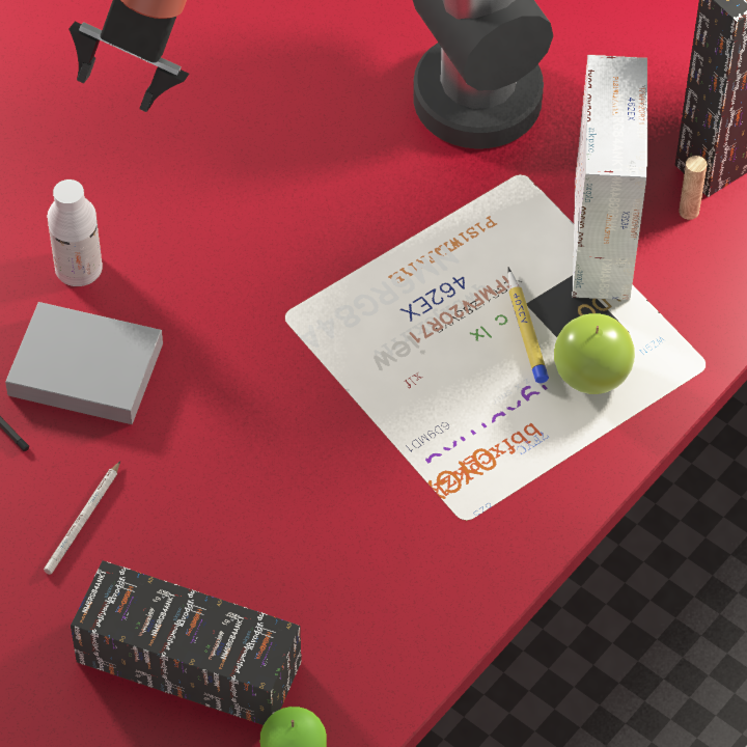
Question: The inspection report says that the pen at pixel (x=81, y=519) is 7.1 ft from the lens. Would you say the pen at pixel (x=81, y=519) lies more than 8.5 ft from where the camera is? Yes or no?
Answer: no

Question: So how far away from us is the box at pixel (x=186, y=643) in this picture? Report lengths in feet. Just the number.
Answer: 6.7

